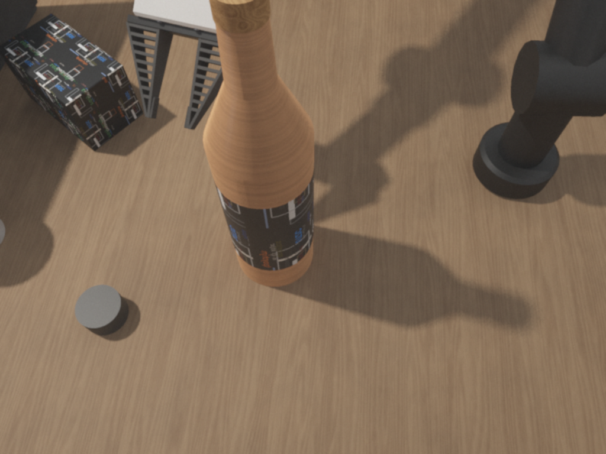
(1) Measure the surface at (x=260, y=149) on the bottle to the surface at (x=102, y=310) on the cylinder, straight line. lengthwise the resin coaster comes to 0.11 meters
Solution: 0.25 meters
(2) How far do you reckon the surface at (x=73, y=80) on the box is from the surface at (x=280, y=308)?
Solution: My estimate is 0.32 meters.
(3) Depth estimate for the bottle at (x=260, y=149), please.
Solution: Maybe 0.31 meters.
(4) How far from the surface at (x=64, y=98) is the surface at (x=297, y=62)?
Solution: I get 0.27 meters.
